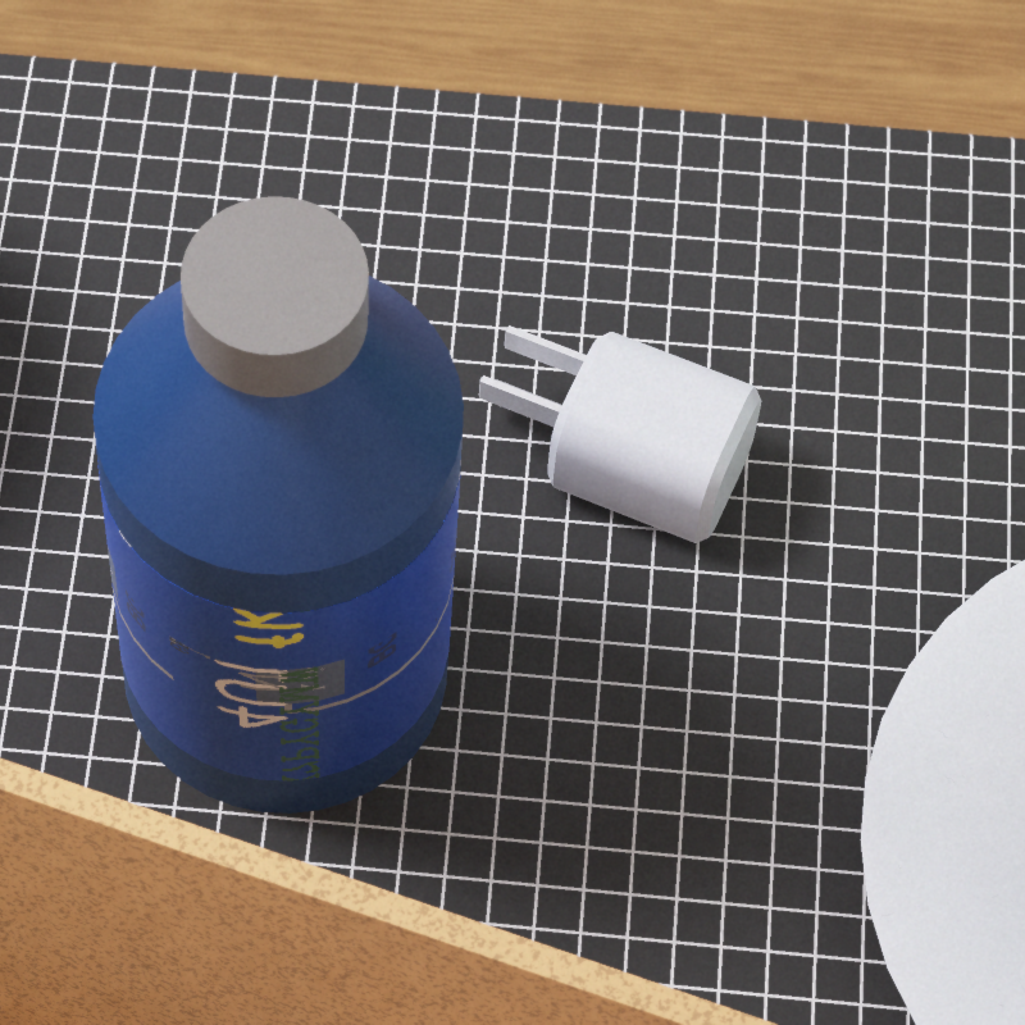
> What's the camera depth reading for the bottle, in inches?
Approx. 22.3 inches.
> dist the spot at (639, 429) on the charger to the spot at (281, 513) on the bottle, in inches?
Approx. 4.7 inches.
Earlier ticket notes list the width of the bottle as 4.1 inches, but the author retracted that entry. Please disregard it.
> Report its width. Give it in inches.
Approx. 2.4 inches.
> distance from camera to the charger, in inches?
Approx. 26.2 inches.
